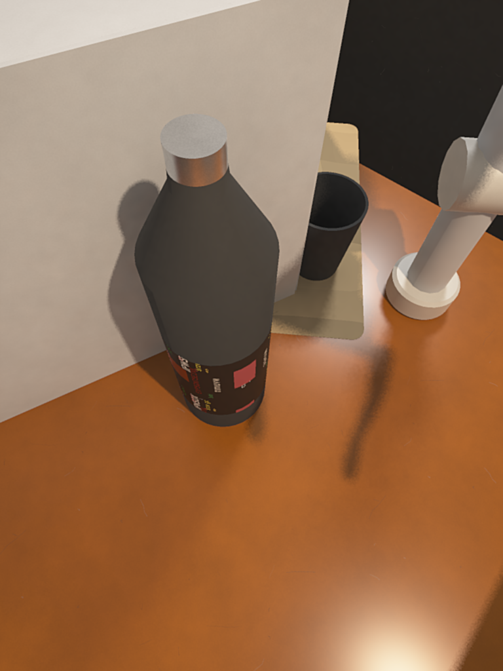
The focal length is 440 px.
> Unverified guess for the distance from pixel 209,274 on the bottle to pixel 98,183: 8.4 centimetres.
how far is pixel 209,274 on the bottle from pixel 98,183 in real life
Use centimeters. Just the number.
10.6
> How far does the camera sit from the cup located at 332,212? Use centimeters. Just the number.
51.5
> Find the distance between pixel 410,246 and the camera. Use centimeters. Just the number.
56.4
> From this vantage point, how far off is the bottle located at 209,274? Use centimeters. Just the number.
23.4
